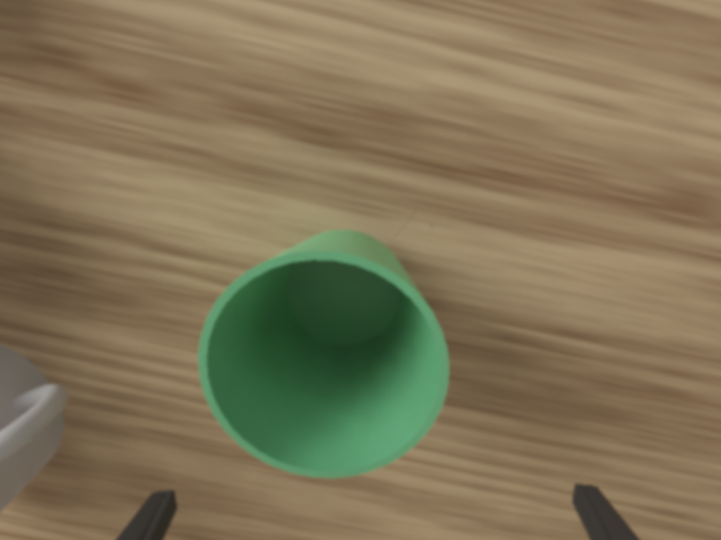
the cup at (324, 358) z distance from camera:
28.3 centimeters
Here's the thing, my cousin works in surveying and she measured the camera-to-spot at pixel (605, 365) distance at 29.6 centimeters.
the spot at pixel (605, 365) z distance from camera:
29.6 centimeters
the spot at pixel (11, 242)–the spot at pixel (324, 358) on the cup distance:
16.1 centimeters
